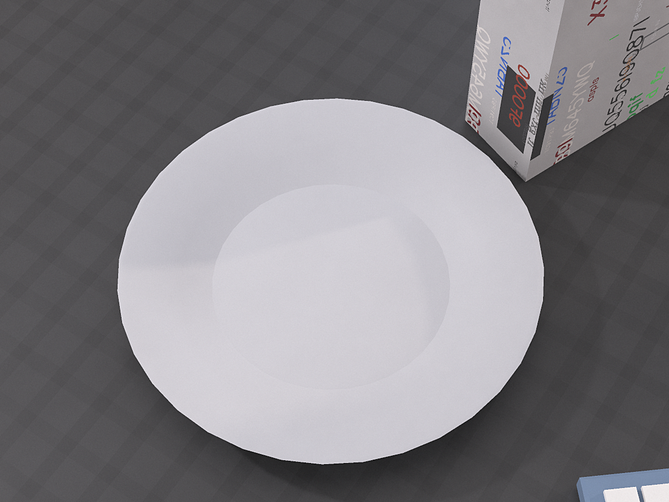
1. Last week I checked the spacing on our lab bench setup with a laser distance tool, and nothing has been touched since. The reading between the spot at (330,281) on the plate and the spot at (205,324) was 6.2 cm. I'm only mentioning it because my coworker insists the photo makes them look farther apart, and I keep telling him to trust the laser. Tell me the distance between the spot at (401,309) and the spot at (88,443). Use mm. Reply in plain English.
153 millimetres
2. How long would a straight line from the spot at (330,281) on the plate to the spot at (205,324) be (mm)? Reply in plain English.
62 millimetres
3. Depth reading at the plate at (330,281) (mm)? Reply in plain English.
The camera is 543 millimetres from the plate at (330,281).
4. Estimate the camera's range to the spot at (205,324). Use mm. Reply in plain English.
The camera is 529 millimetres from the spot at (205,324).
